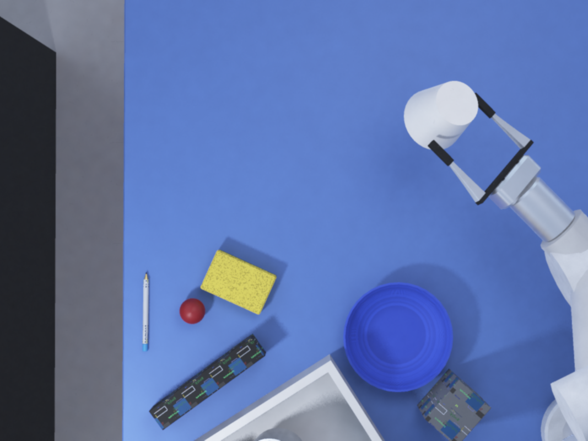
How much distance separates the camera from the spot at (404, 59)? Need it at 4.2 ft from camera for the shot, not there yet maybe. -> about 5.8 ft
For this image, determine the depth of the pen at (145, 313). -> about 5.8 ft
